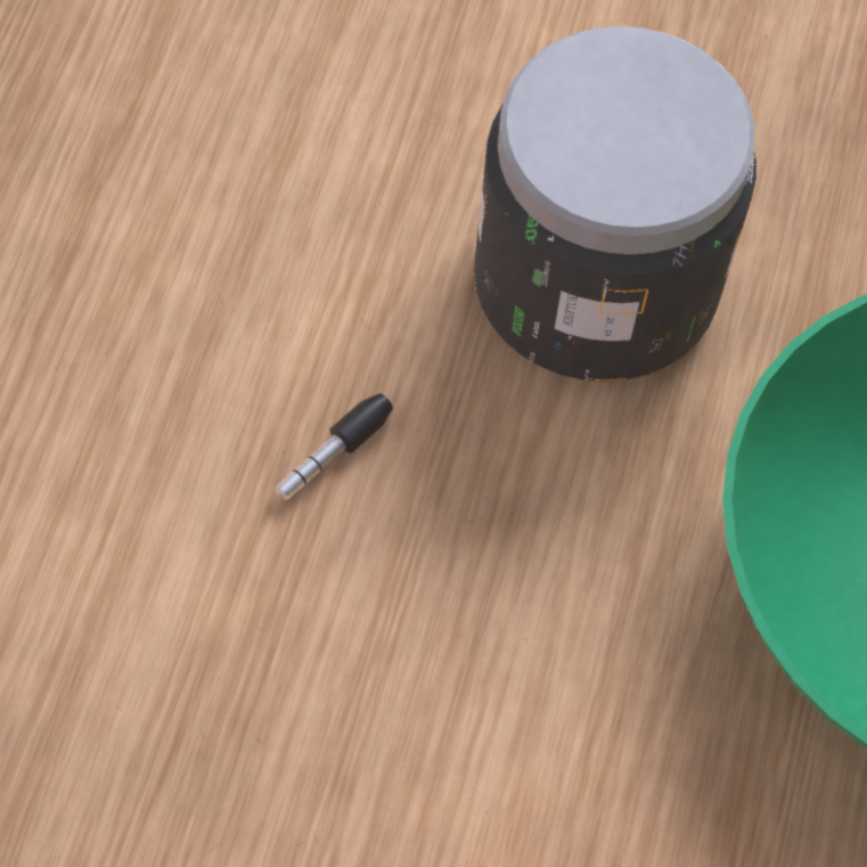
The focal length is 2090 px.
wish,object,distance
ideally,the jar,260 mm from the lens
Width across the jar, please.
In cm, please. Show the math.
Depth ≈ 69.3 cm
Endpoints: (484, 163), (737, 243)
Size in pixels = sqrt((737 - 484)^2 + (243 - 163)^2) = 265 px
Actual size = depth * size in pixels / focal length = 69.3 * 265 / 2090 = 8.8 cm
